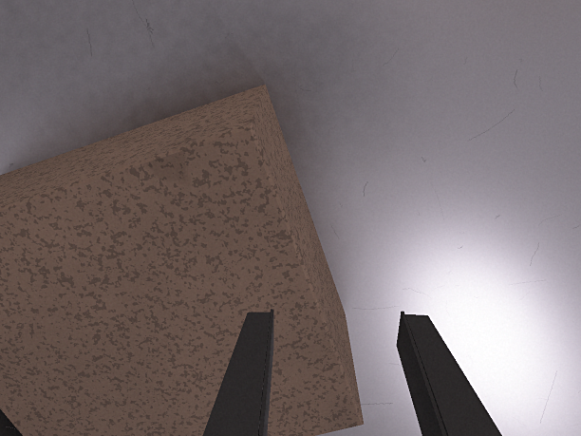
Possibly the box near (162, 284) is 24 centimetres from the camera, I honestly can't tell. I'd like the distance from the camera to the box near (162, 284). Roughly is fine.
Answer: 13 centimetres
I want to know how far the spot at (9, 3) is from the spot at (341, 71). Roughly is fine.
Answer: 12 centimetres
